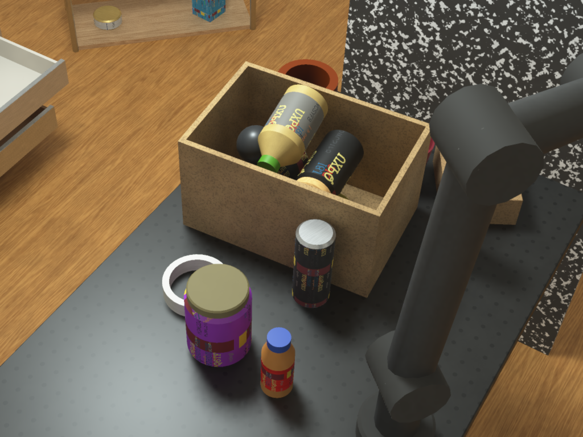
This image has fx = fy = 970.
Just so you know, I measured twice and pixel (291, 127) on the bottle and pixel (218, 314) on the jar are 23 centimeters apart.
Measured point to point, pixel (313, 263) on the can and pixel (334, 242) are 3 centimeters apart.
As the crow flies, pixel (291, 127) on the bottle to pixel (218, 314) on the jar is 23 centimeters.
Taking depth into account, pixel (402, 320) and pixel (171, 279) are 34 centimeters apart.
